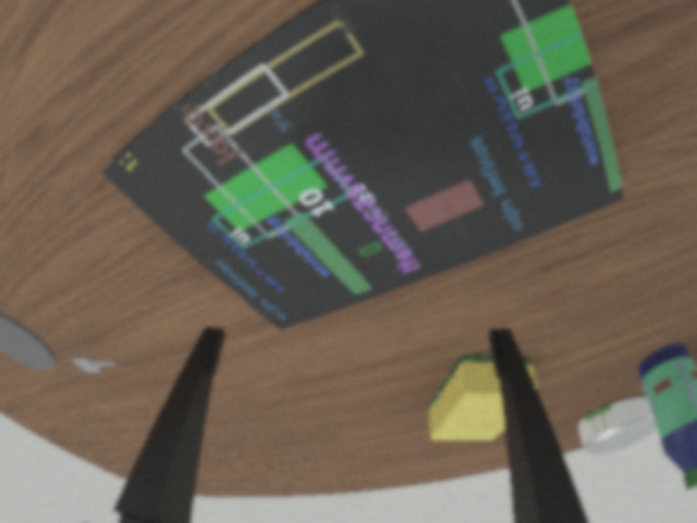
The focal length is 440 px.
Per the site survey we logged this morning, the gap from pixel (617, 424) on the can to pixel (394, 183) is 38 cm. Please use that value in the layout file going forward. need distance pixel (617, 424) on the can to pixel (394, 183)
38 cm.
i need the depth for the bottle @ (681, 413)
27.9 cm.
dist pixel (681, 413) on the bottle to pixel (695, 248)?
15.1 cm.
